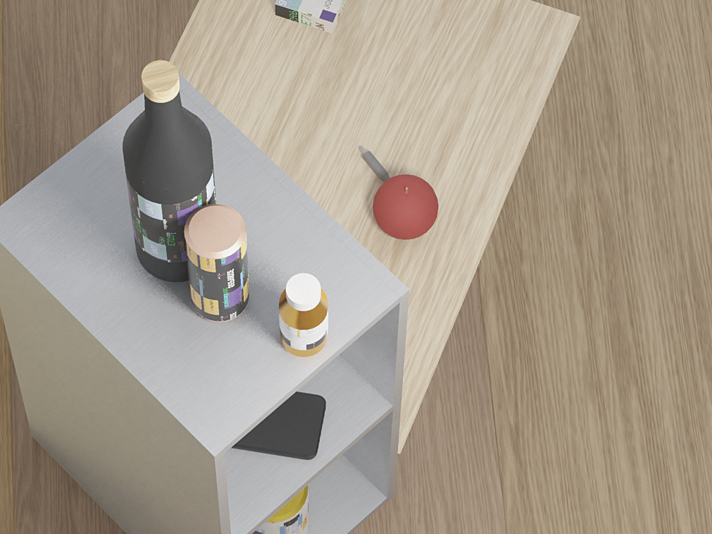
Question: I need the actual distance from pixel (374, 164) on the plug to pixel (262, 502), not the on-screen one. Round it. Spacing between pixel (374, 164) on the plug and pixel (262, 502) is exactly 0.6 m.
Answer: Pixel (374, 164) on the plug and pixel (262, 502) are 0.6 m apart.

